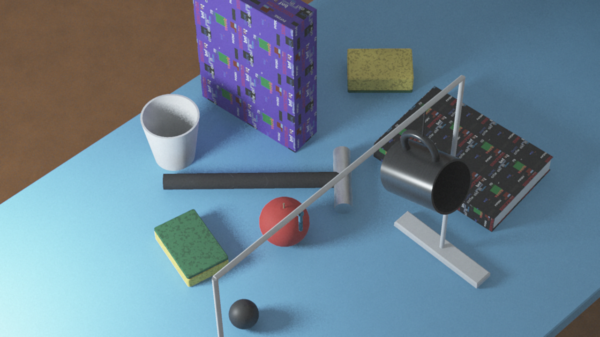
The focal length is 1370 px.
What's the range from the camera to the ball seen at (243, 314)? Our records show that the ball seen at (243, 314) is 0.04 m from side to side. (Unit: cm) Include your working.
Physical span = 4.0 cm (from the question)
Edge pixels: (228, 314), (258, 314)
Span in pixels = 258 - 228 = 30 px
Distance from the camera = focal length * physical span / span in pixels = 1370 * 4.0 / 30 = 182.7 cm
